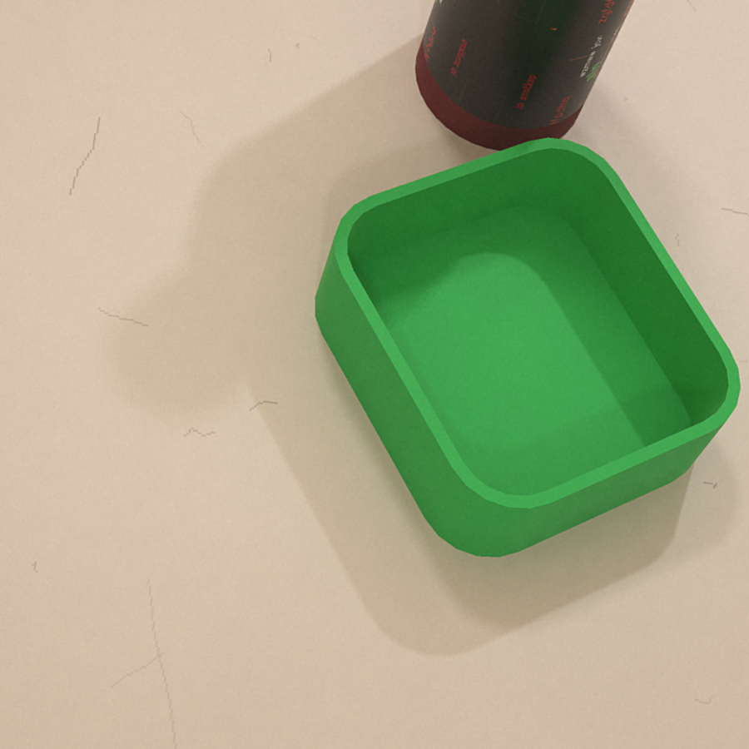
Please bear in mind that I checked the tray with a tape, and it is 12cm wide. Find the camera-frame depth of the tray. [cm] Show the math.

Actual size = 12.0 cm (as stated)
Edge pixels: (371, 422), (669, 255)
Size in pixels = √((669 − 371)² + (422 − 255)²) = 342 px
Focal length ≈ 1860 px
Depth = focal length × actual size ÷ size in pixels = 1860 × 12.0 ÷ 342 = 65.3 cm
